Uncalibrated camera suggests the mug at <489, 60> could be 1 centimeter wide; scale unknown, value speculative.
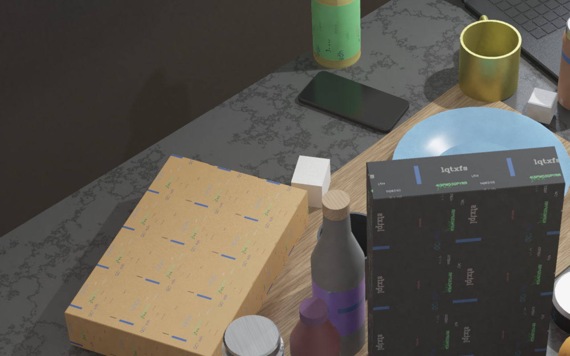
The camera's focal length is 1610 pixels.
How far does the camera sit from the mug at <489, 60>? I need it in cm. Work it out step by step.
Real size ≈ 7.9 cm
Opposite edges: (459, 56), (519, 61)
Size in the image = √((519 − 459)² + (61 − 56)²) = 60 px
Distance from the camera = focal length × real size / size in the image = 1610 × 7.9 / 60 = 212.0 cm
